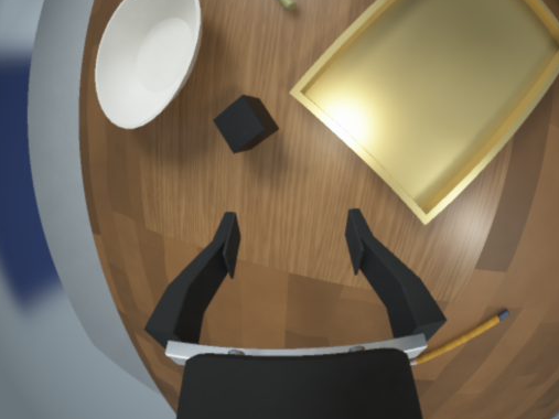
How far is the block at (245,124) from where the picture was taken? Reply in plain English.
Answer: Along the camera's viewing axis, the block at (245,124) is 14.6 cm out.
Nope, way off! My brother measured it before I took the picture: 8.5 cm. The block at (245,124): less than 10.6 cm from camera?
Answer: yes
